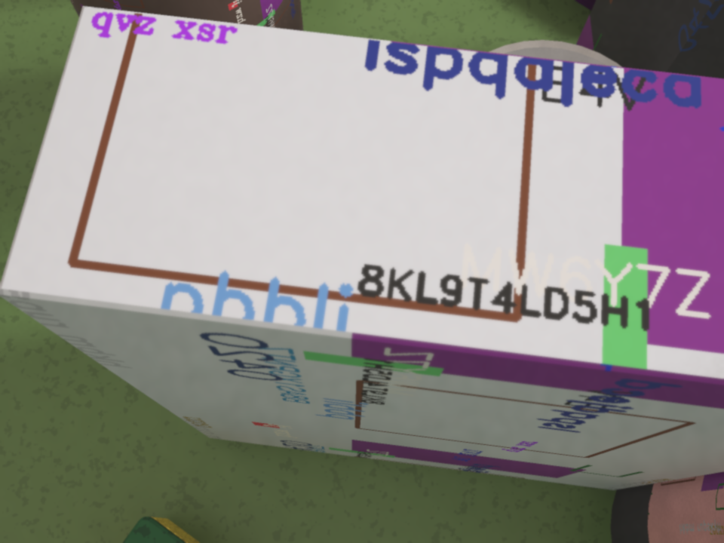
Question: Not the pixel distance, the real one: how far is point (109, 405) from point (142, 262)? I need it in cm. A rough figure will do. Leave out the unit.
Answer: 21

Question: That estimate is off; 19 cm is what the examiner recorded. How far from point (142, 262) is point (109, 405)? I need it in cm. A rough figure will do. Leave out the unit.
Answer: 19

